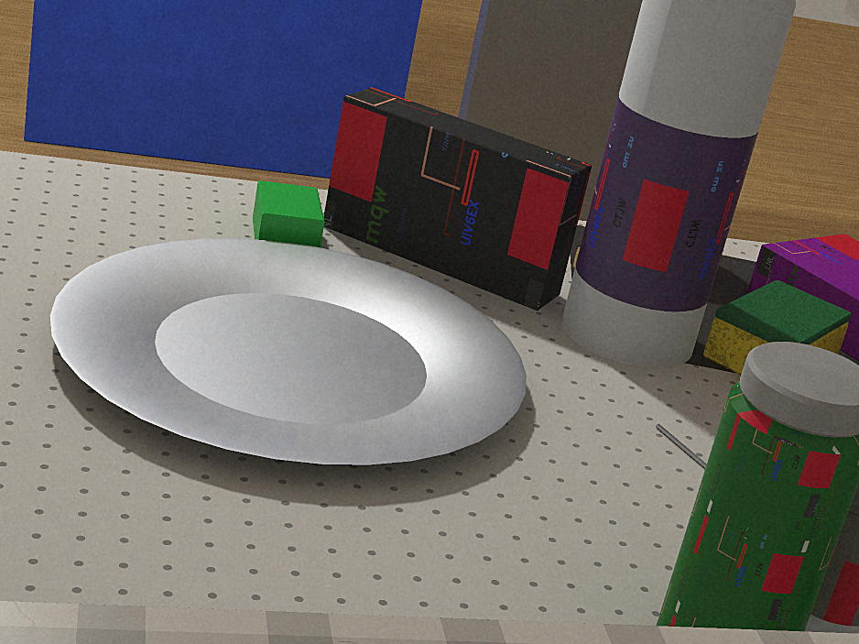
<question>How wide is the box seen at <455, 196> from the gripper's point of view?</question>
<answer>10.2 cm</answer>
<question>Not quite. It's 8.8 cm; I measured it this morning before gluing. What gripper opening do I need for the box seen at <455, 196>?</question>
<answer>8.8 cm</answer>
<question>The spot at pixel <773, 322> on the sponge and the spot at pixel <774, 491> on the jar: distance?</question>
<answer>30.9 cm</answer>
